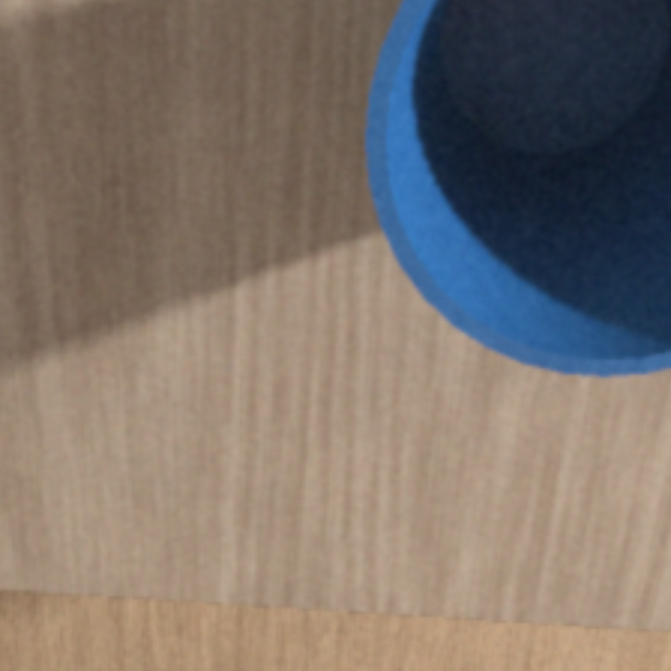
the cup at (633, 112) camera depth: 23.6 cm
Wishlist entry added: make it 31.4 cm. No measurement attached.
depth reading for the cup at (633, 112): 23.6 cm
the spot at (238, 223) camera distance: 25.4 cm
